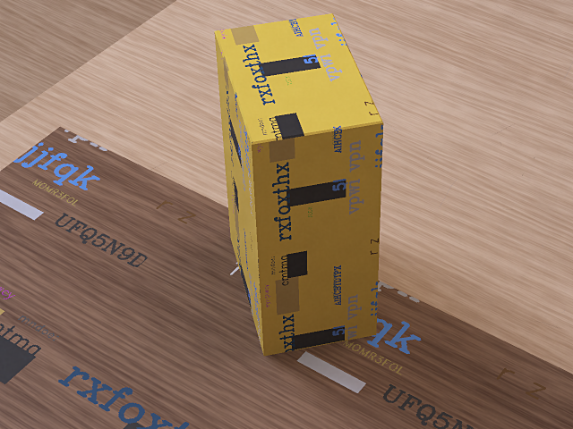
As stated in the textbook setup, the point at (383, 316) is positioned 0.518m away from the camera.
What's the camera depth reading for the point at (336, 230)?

about 0.464m

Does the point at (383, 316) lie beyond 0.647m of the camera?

no

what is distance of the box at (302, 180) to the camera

about 0.444m

